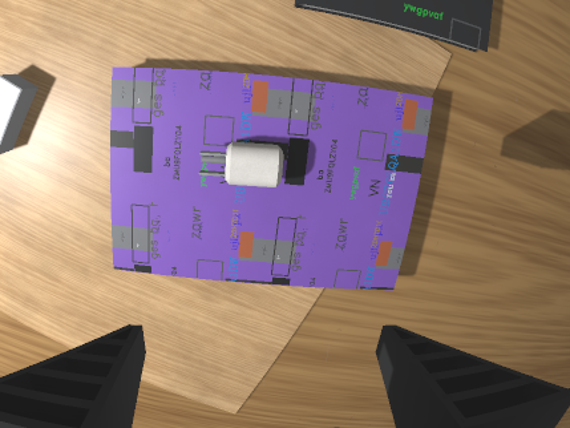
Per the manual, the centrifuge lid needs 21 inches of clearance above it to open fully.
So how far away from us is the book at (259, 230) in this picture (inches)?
about 11 inches
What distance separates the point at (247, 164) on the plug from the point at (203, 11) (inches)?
about 4.6 inches
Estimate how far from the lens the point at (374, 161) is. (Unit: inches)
about 10.6 inches
